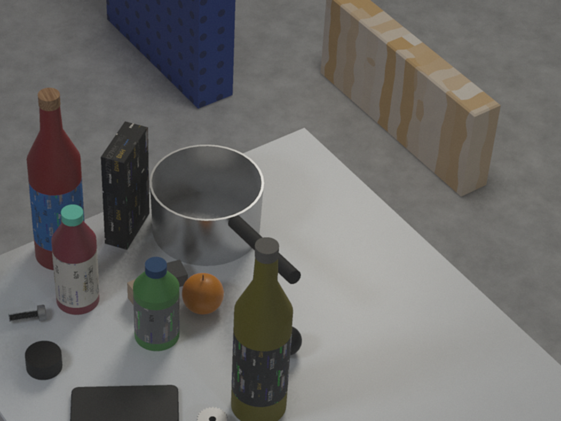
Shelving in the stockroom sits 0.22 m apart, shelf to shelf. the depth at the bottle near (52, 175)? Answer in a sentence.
The distance between the lens and the bottle near (52, 175) is 2.1 m.
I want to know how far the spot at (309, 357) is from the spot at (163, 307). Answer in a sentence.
The direct distance between the spot at (309, 357) and the spot at (163, 307) works out to 0.22 m.
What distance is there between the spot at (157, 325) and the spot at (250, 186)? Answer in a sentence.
From the spot at (157, 325) to the spot at (250, 186) it is 0.33 m.
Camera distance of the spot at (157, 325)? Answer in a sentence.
Seen from the camera, the spot at (157, 325) lies at a depth of 2.08 m.
